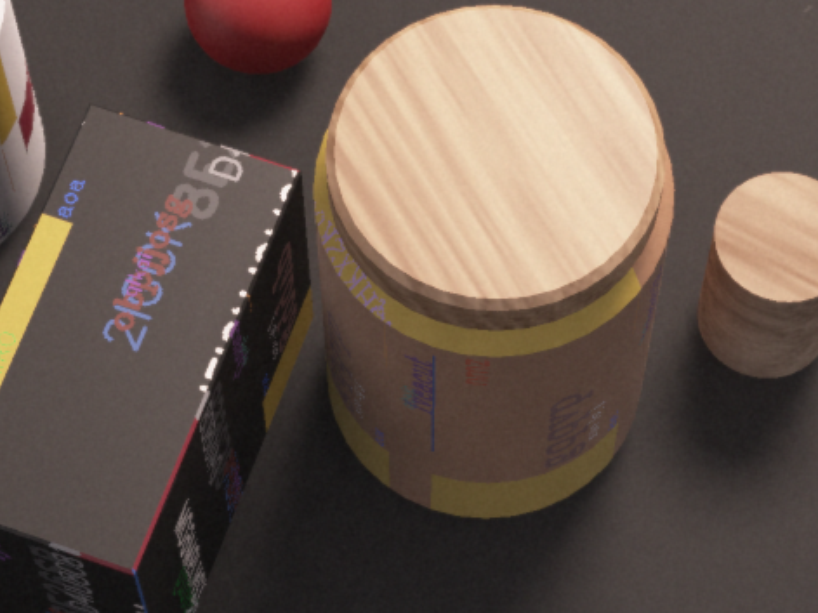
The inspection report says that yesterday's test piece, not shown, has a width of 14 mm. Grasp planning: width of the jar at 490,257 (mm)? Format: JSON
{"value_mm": 78}
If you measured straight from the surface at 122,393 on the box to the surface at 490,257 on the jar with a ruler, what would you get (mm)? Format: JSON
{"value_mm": 95}
